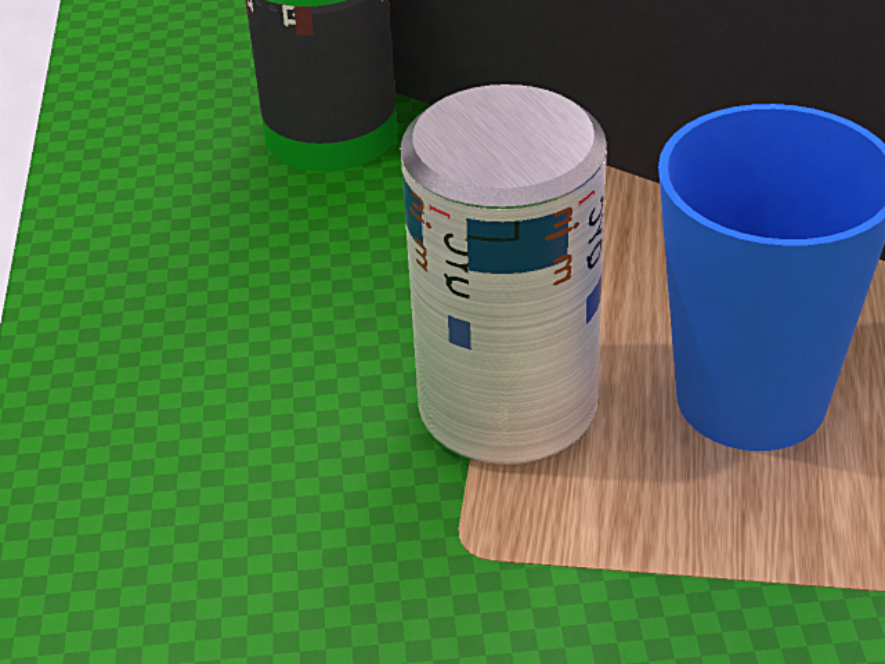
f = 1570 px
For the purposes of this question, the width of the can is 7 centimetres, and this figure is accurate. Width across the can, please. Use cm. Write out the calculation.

Real size ≈ 7.0 cm (given)
Answer: 7.0 cm
